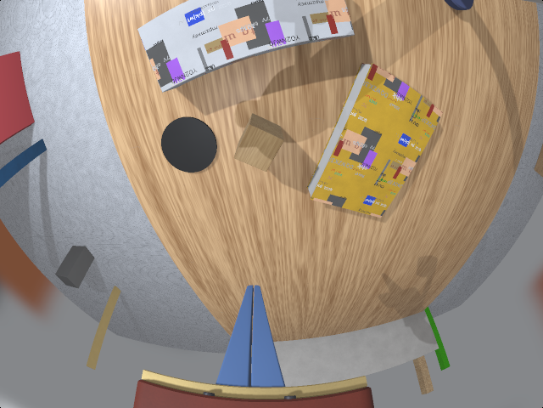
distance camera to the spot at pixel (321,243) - 46 centimetres.
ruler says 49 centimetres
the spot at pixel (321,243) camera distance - 49 centimetres.
